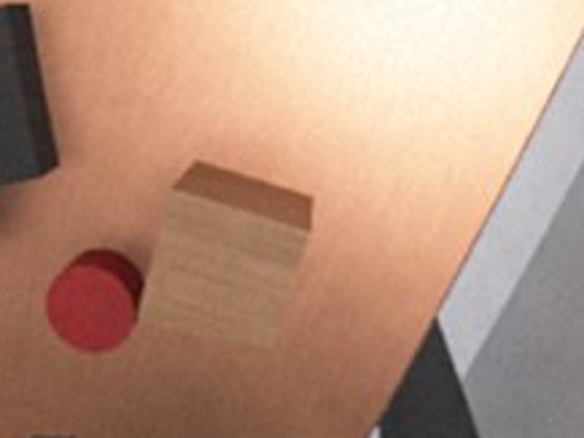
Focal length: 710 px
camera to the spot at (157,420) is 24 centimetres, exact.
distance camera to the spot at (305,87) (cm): 20.7
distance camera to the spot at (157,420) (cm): 24
